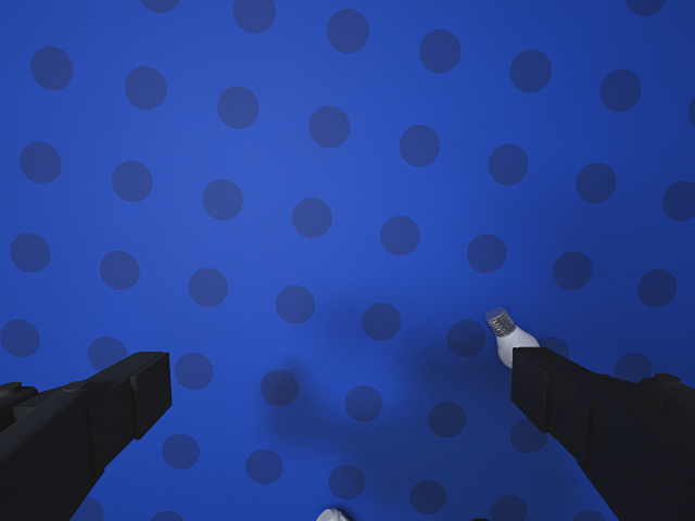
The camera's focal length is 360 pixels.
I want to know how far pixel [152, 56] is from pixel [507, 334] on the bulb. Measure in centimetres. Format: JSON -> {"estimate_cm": 28.2}
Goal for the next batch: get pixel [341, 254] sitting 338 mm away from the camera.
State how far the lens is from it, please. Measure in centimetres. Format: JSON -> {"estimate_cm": 24}
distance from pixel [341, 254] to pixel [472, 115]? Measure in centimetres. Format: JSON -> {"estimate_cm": 12.2}
